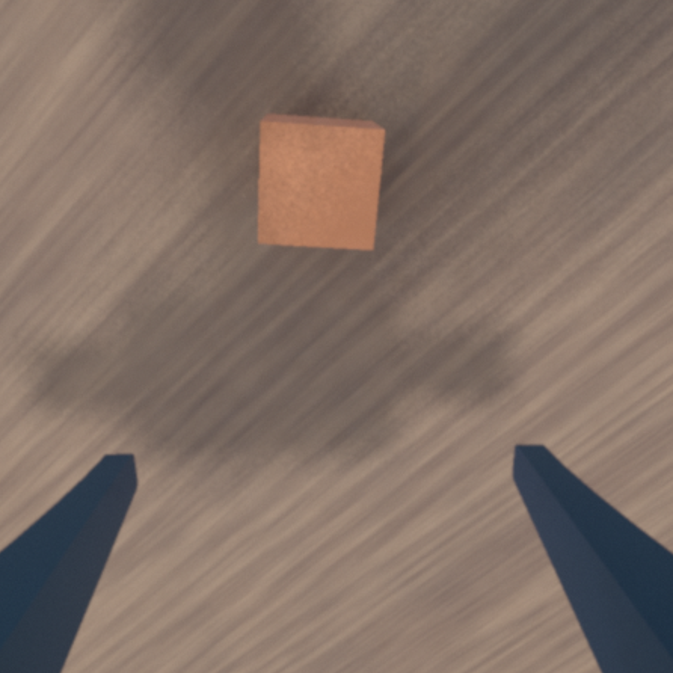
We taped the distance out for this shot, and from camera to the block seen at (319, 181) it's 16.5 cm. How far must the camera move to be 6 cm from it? 10.5 cm.
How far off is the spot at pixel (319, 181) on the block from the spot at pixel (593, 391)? Around 14.3 cm.
